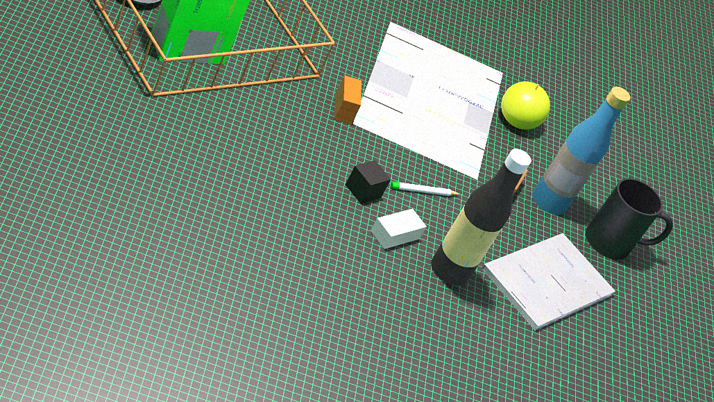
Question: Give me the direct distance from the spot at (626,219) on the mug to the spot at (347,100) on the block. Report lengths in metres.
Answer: approx 0.45 m

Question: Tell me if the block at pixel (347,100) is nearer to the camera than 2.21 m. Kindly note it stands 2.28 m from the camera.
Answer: no

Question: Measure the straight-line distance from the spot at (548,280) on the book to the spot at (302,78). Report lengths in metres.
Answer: Straight line: 0.53 m.

